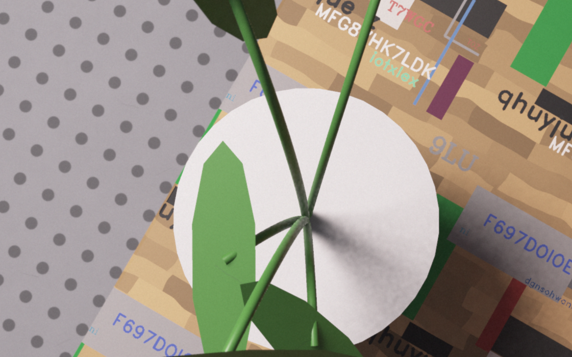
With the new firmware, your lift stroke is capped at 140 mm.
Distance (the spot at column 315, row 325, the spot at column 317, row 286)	108 mm
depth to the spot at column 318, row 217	652 mm
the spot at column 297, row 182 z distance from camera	532 mm
